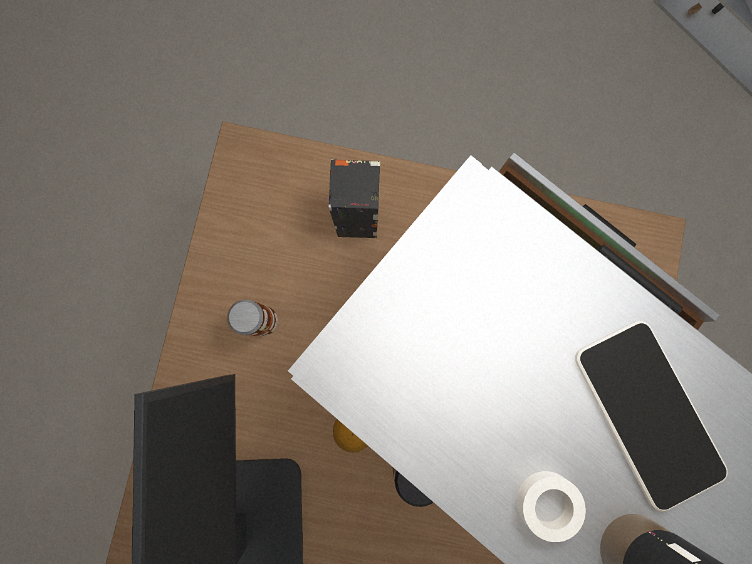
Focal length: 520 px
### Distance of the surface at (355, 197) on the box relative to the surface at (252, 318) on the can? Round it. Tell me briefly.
~0.24 m

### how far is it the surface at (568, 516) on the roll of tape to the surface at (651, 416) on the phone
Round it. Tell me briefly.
0.11 m

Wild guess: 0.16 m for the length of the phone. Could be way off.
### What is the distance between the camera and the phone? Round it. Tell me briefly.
0.45 m or so.

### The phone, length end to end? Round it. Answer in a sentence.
It's 0.15 m long.

